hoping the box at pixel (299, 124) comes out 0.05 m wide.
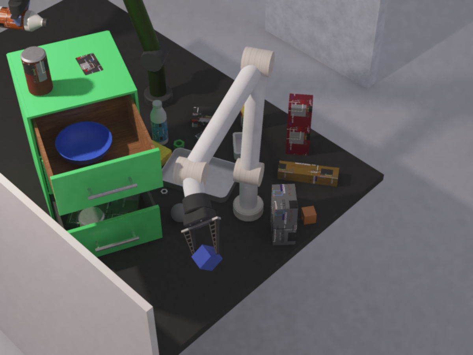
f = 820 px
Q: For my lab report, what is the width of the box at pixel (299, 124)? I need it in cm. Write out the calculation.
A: Depth ≈ 257.4 cm
Edge pixels: (287, 123), (310, 125)
Size in the image = √((310 - 287)² + (125 - 123)²) = 23 px
Physical size = depth · size in the image / focal length = 257.4 · 23 / 820 = 7.2 cm
